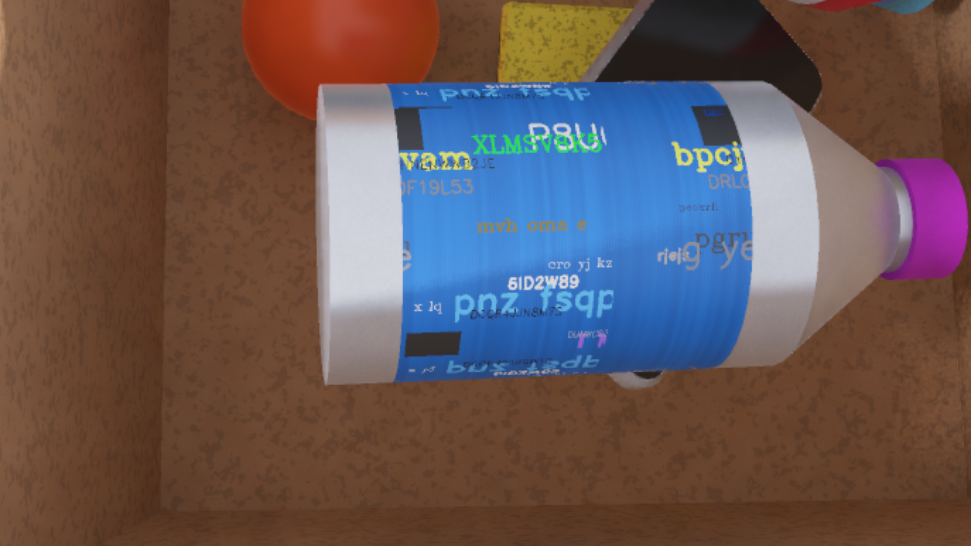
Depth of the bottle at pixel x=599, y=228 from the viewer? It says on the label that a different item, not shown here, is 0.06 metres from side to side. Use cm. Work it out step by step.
Real span ~ 6.5 cm
Edges: (640, 82), (643, 371)
Span in the image = sqrt((643 - 640)**2 + (371 - 82)**2) = 289 px
Focal length ~ 1280 px
Distance from the camera = focal length * real span / span in the image = 1280 * 6.5 / 289 = 28.8 cm
